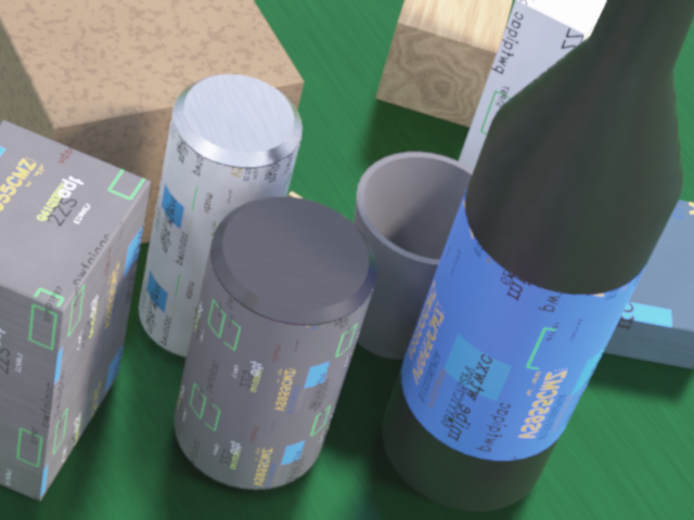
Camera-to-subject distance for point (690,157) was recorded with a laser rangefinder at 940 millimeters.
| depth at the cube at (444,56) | 890 millimeters |
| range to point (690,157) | 940 millimeters |
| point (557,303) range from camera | 649 millimeters |
